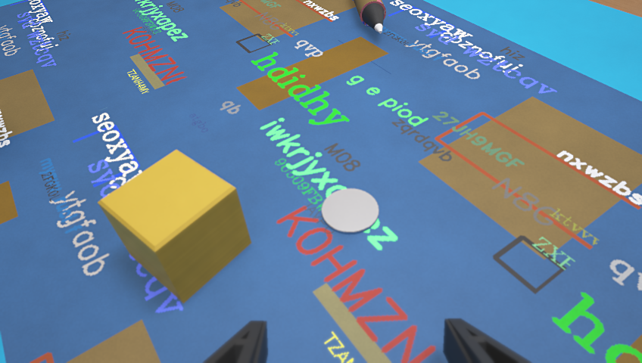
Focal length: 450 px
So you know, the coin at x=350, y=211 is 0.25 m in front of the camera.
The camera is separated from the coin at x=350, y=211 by 0.25 m.
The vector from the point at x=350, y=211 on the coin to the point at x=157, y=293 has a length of 0.11 m.
